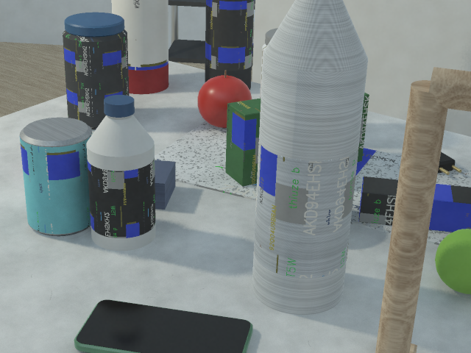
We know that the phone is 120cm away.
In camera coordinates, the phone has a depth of 120cm.
